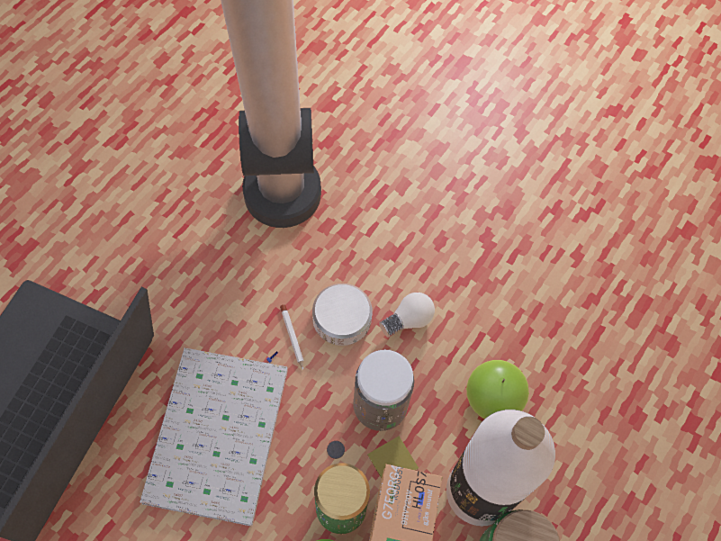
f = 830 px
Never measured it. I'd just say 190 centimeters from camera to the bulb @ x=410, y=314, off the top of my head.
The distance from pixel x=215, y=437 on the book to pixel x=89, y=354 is 21.9 centimeters.
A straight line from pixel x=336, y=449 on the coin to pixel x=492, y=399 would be 22 centimeters long.
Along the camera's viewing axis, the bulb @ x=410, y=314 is 116.8 centimeters out.
